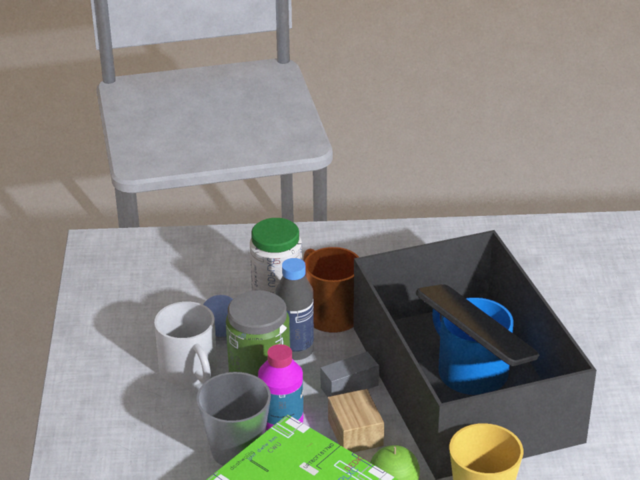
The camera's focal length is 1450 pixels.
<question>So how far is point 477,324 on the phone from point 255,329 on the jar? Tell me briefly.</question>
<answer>Roughly 0.28 m in a straight line.</answer>
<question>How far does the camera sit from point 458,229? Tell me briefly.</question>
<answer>Close to 2.17 m.</answer>
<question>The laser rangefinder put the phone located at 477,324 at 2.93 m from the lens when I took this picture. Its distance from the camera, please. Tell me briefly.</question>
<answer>2.93 m.</answer>
